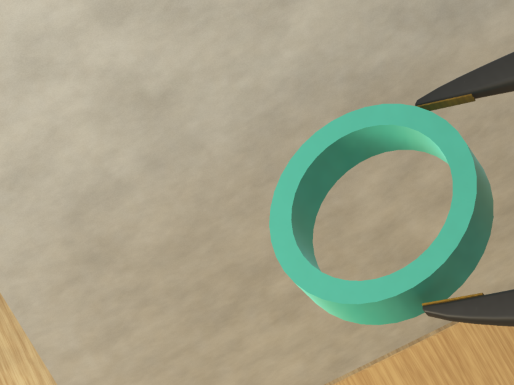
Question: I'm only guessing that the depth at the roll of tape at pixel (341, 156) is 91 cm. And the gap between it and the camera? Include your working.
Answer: True size: about 9.6 cm
Endpoints: (304, 292), (460, 136)
Size in pixels = sqrt((460 - 304)^2 + (292 - 136)^2) = 221 px
Focal length: about 1540 px
Depth = focal length * true size / size in pixels = 1540 * 9.6 / 221 = 66.9 cm
